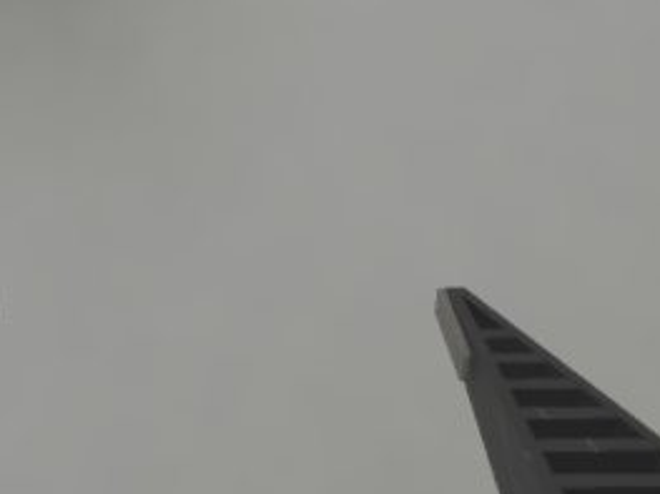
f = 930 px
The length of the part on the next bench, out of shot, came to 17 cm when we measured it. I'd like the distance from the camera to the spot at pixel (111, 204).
30.9 cm
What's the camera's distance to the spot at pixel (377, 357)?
36.3 cm
